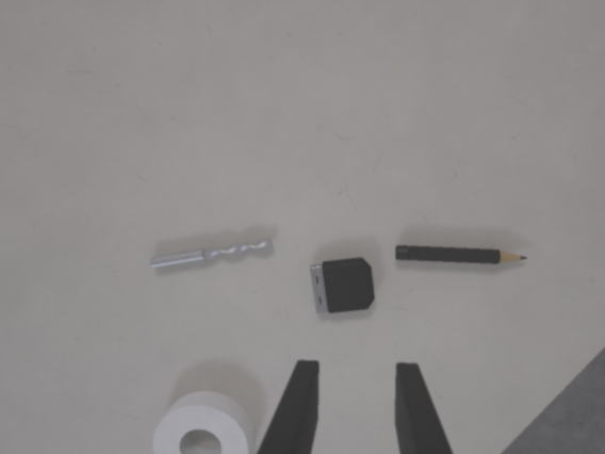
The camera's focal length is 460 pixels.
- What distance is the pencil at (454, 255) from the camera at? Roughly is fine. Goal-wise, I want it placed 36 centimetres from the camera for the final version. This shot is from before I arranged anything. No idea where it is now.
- 31 centimetres
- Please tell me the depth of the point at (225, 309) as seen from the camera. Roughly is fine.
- 35 centimetres
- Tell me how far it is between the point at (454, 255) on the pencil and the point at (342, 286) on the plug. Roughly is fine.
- 8 centimetres
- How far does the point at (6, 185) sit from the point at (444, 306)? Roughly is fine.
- 32 centimetres
